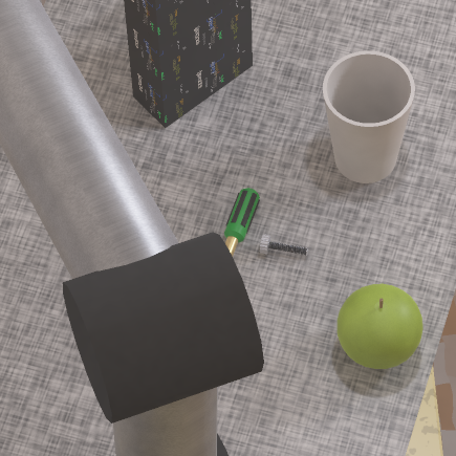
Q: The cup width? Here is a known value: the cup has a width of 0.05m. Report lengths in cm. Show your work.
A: Actual size = 5.0 cm (given)
There's nothing to calculate: the width is 5.0 cm.
